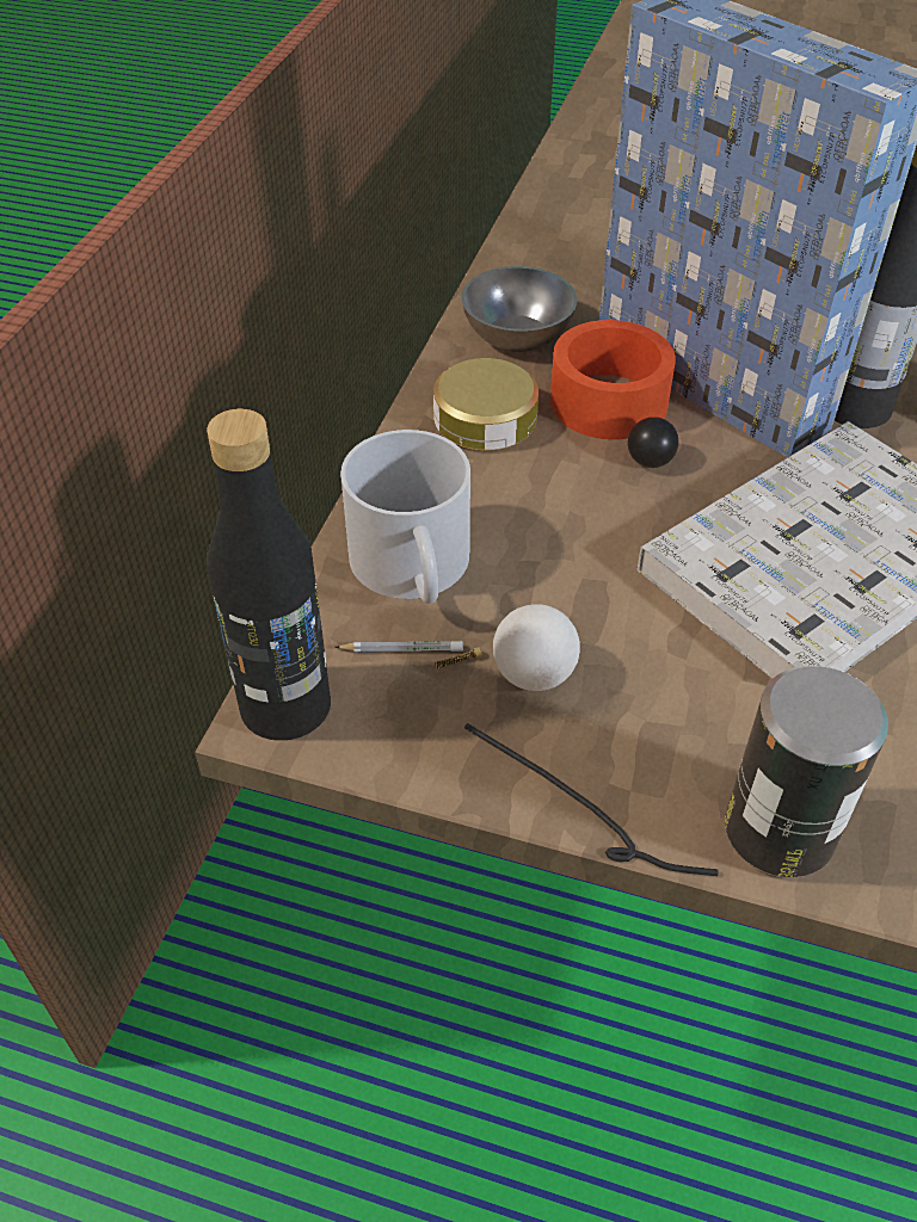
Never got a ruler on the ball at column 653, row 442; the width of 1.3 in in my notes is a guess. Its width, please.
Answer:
1.5 in.
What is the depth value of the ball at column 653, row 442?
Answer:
35.6 in.
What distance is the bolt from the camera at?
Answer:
31.3 in.
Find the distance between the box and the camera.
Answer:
33.2 in.
